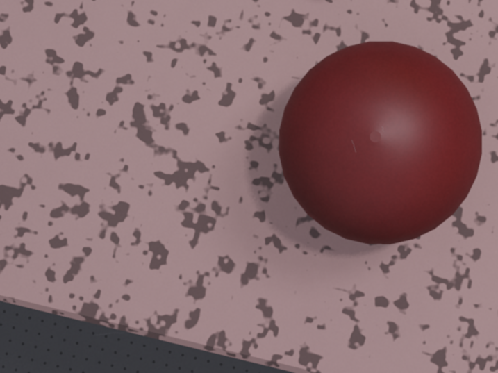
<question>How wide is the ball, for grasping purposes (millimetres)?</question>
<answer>~54 mm</answer>
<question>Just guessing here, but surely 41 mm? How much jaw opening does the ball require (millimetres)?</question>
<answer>~54 mm</answer>
